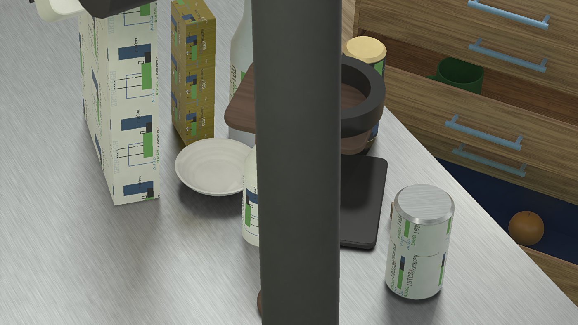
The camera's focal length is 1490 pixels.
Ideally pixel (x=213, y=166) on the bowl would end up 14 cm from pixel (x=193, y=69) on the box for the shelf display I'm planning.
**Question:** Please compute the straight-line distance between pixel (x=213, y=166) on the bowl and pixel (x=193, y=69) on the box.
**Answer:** About 12.4 cm

